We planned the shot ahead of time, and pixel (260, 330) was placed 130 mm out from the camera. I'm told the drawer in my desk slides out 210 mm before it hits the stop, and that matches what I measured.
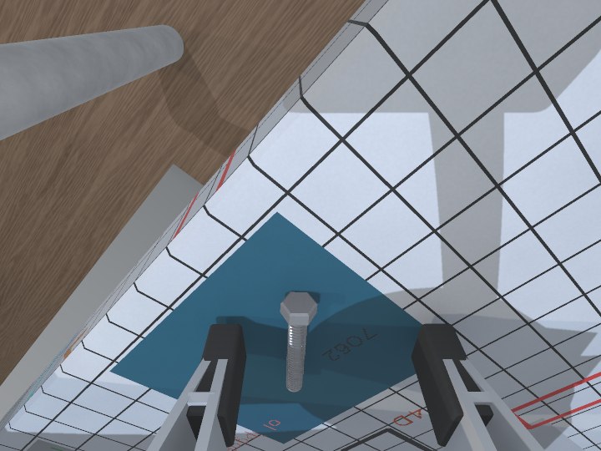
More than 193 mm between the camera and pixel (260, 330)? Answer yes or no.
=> No.
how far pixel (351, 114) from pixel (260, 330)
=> 88 mm.
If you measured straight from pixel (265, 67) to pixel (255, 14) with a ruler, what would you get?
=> 151 mm.
